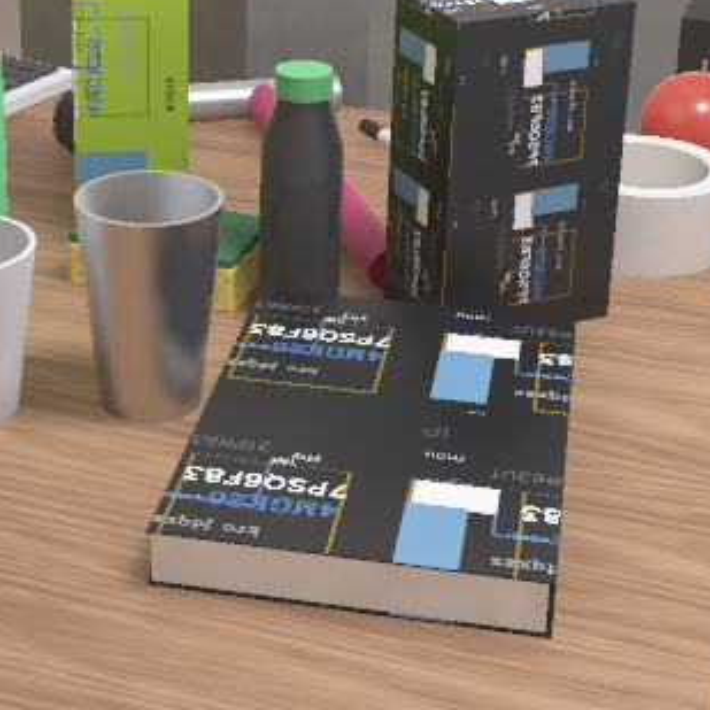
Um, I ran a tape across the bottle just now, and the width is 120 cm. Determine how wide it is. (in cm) It looks closer to 4.1 cm, so I'd double-check that 120 cm.
